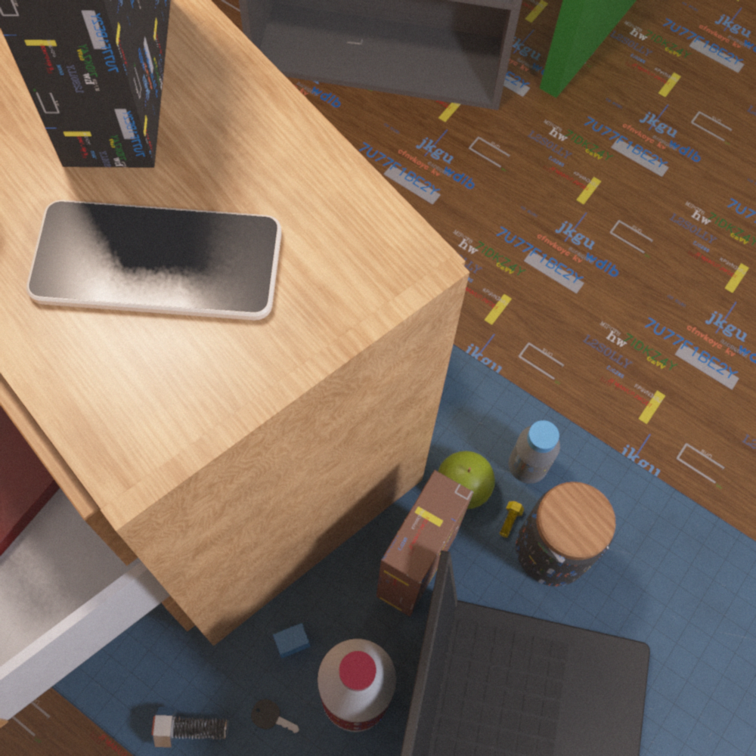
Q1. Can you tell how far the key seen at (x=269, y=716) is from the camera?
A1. 950mm.

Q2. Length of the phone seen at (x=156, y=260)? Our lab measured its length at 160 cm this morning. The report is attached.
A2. That 160 cm doesn't fit this picture. I'd estimate 156mm.

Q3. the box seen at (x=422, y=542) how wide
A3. 40mm.

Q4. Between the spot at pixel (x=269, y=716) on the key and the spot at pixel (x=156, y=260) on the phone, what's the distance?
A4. 517mm.

